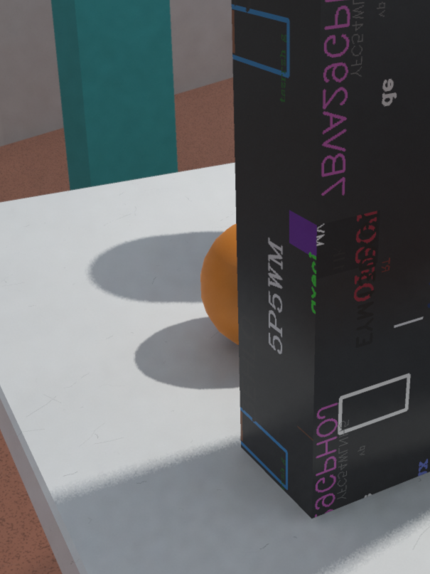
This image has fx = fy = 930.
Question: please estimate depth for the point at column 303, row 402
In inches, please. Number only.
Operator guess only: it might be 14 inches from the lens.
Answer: 12.8

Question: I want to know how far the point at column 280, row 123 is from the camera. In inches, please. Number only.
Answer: 11.6

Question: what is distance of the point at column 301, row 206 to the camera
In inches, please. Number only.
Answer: 11.7

